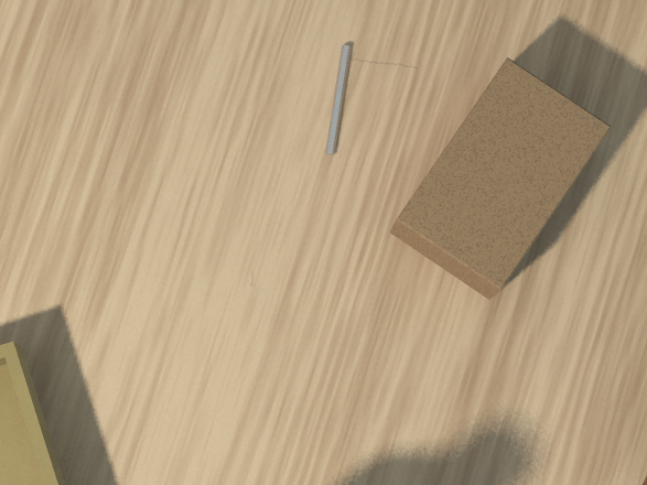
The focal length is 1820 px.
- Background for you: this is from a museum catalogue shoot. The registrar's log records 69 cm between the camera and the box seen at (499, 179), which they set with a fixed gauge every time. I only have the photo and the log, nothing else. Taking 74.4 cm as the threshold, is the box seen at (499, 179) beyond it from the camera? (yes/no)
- No.
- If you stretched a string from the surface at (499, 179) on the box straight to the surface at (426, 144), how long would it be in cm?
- 4.7 cm.
